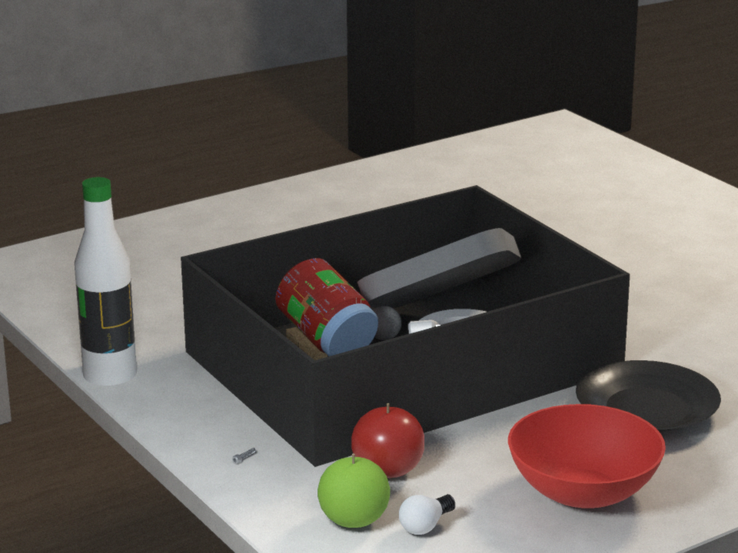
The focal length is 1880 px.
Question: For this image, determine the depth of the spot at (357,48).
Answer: Approximately 4.43 m

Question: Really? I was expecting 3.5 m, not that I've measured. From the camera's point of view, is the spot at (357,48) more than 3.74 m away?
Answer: Yes

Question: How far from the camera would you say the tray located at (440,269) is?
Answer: Approximately 2.08 m

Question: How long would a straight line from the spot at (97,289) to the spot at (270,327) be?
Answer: Approximately 0.22 m

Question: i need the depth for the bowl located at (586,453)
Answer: Approximately 1.92 m

